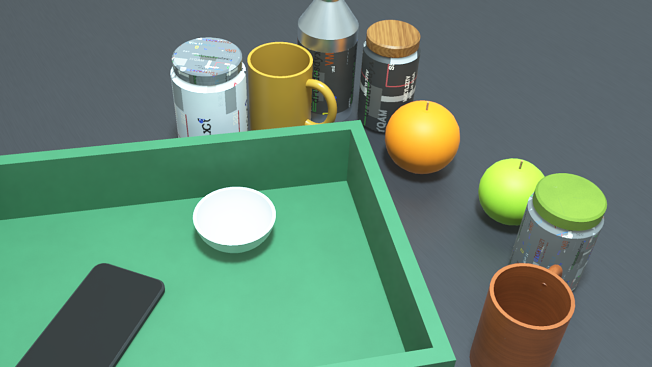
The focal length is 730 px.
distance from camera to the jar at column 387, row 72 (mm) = 810
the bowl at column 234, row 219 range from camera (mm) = 748
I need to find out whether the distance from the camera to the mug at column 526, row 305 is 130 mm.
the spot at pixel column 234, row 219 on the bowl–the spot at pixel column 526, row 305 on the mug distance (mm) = 299
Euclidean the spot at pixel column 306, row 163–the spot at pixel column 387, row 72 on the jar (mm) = 140
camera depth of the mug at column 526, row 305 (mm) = 633
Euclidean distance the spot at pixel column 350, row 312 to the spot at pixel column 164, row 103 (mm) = 384
